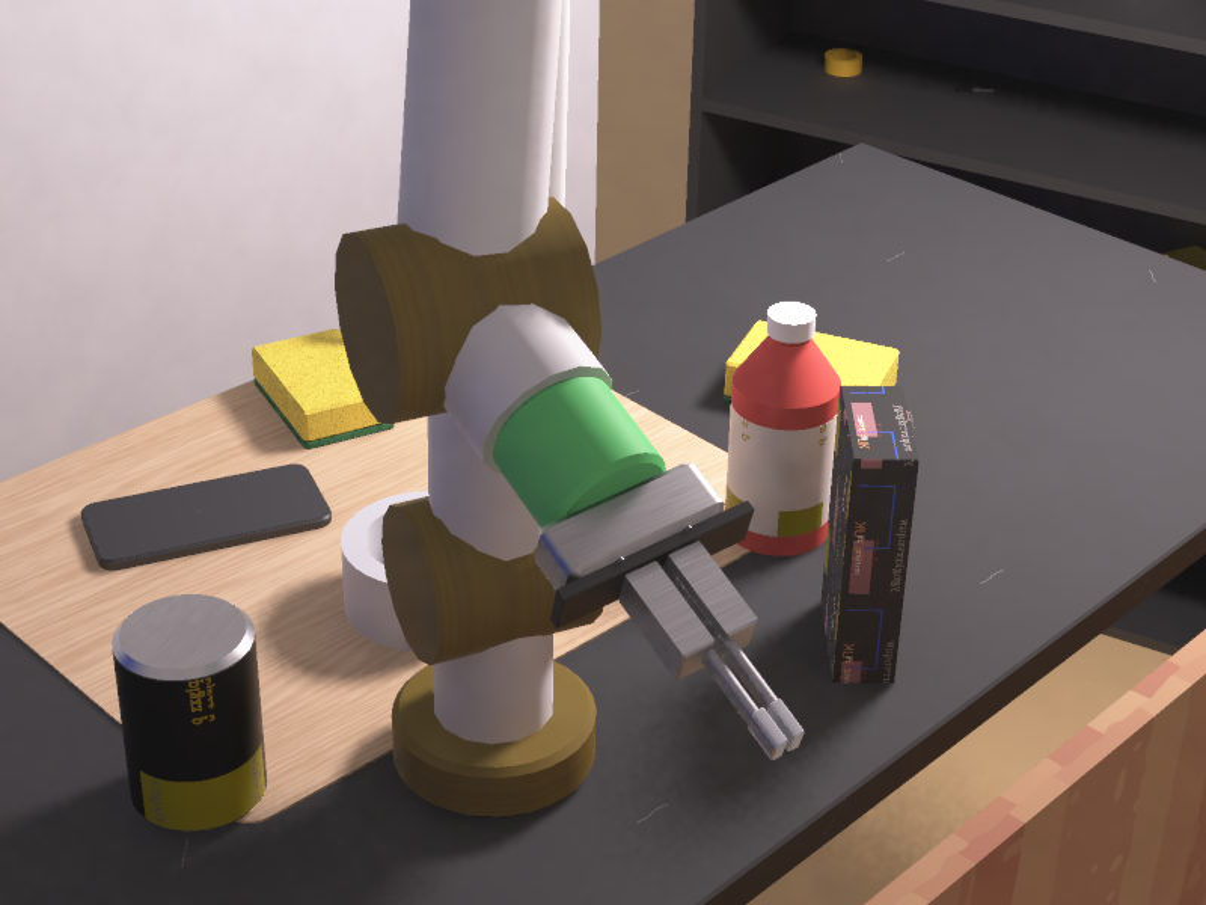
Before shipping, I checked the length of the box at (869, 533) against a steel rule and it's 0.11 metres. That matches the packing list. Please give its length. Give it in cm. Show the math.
True size = 11.0 cm, as given
No estimate is needed, so the answer is 11.0 cm.
